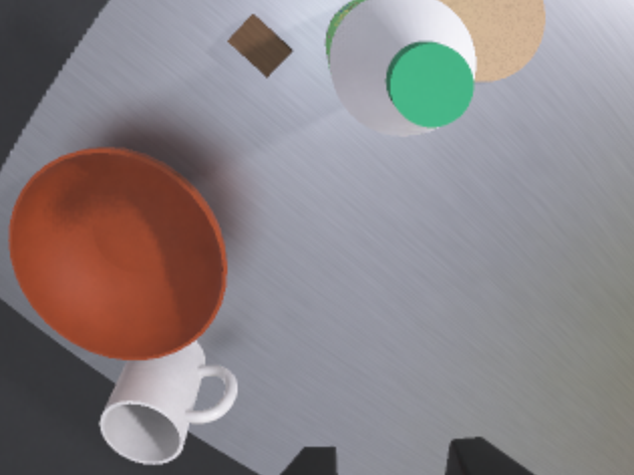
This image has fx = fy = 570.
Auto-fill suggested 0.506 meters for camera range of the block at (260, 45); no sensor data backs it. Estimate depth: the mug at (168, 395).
Close to 0.409 meters.
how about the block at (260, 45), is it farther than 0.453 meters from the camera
no
